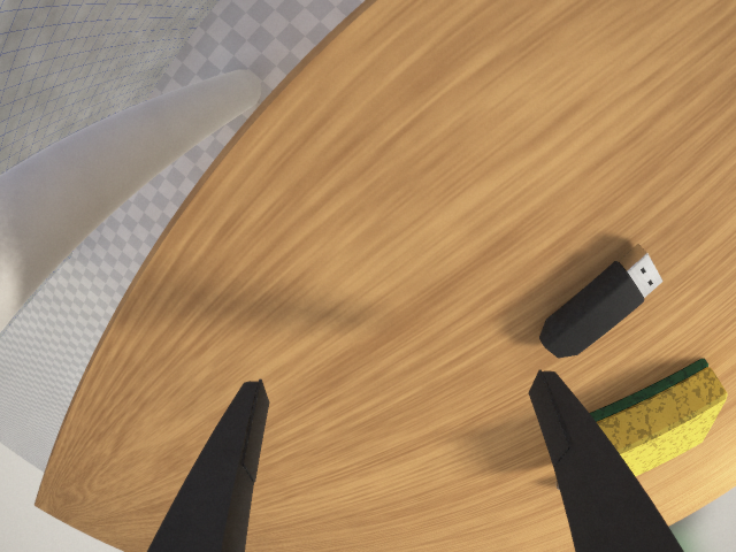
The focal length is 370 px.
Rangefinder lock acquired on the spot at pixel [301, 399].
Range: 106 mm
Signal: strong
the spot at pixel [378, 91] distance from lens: 57 mm
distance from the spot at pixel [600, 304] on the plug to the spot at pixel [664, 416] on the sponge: 69 mm
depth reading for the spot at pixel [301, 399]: 106 mm
